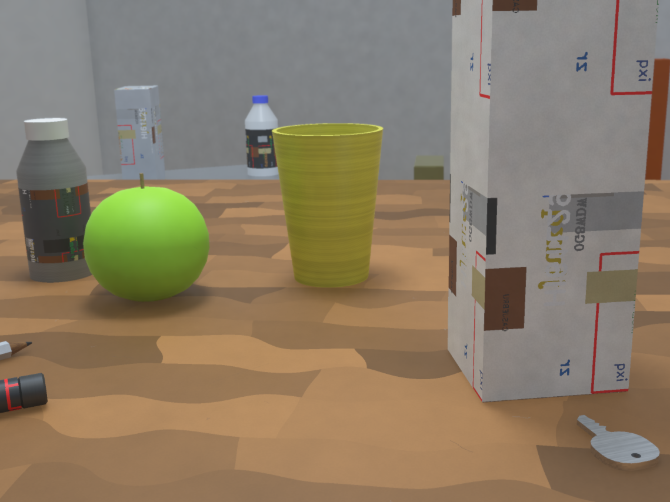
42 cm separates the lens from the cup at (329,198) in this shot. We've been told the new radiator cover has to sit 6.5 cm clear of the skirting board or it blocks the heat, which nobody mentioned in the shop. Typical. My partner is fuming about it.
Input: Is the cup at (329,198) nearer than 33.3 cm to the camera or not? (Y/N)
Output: N.
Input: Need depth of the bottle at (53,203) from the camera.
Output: 44.9 cm.
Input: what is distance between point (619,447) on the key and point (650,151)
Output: 215.5 cm.
